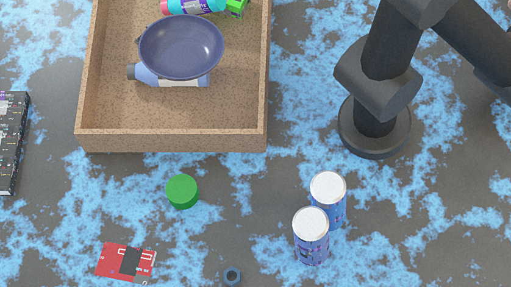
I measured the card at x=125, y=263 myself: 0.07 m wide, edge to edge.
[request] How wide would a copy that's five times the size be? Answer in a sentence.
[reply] Going by the figure you gave, it's 0.35 m.
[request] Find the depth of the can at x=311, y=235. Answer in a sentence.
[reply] The distance between the lens and the can at x=311, y=235 is 1.79 m.
